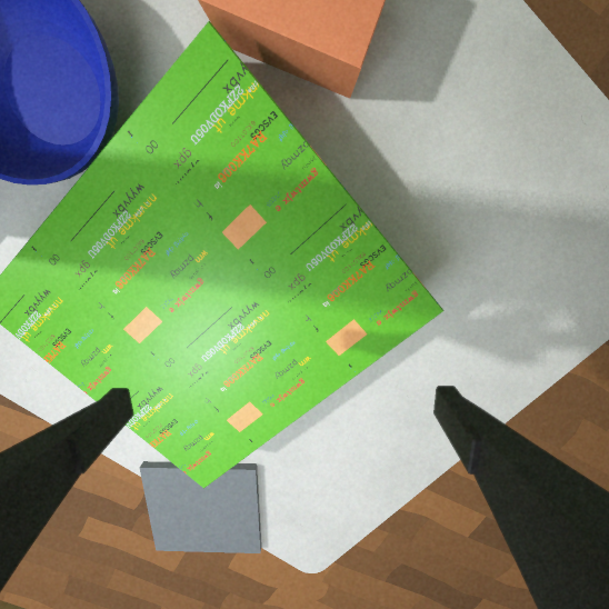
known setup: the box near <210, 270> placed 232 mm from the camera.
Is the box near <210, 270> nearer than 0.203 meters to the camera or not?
No.
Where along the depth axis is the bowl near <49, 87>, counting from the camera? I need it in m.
~0.247 meters.
